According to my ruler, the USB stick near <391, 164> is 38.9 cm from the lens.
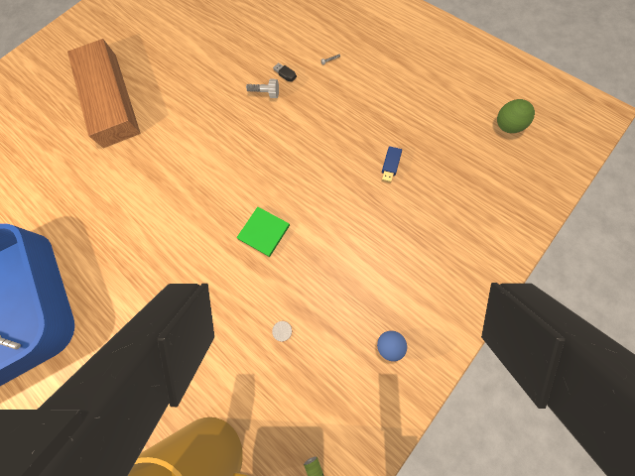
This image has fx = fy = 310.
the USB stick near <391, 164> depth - 38.9 cm
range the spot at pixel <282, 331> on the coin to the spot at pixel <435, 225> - 21.7 cm
